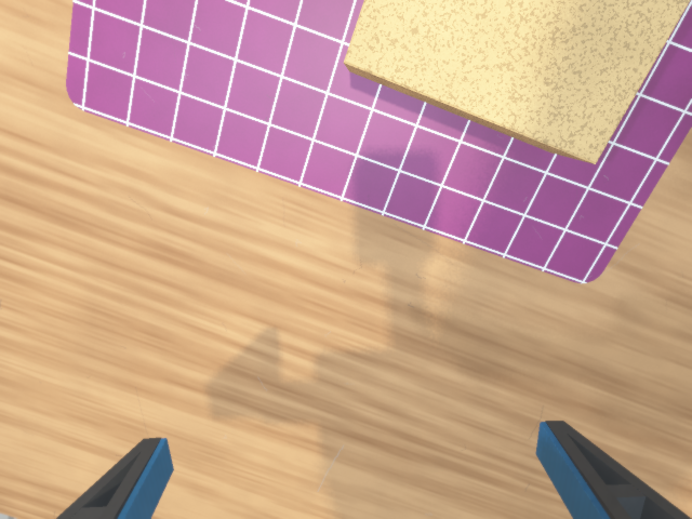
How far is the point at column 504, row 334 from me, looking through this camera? 0.256 m.
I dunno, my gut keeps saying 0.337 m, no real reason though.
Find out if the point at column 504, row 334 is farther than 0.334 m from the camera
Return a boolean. False
